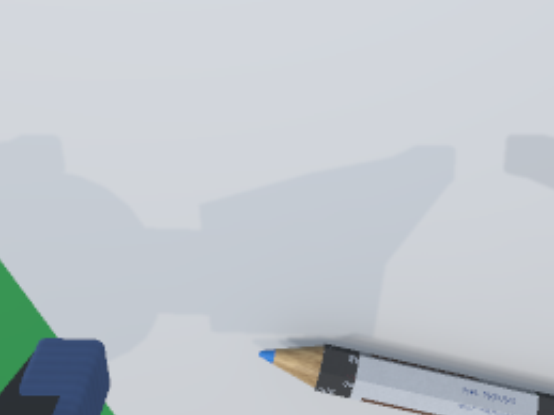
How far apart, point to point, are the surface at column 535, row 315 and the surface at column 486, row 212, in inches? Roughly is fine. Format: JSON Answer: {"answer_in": 1}
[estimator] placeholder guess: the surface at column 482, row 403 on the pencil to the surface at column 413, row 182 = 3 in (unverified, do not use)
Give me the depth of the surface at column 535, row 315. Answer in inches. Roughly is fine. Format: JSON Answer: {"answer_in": 8}
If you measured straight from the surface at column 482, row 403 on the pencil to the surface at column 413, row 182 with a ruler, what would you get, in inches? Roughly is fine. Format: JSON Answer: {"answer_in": 2}
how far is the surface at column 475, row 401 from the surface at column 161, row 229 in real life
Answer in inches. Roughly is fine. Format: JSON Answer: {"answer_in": 3}
